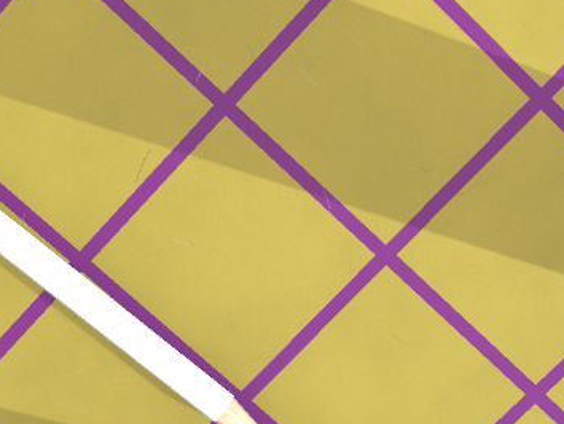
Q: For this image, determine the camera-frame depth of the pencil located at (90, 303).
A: Around 0.252m
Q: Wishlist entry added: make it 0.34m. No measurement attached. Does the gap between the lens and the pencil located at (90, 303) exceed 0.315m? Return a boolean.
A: False
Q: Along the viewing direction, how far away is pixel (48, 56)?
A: Around 0.249m
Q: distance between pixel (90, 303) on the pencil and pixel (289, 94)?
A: Around 0.077m
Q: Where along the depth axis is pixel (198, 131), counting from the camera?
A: Around 0.249m
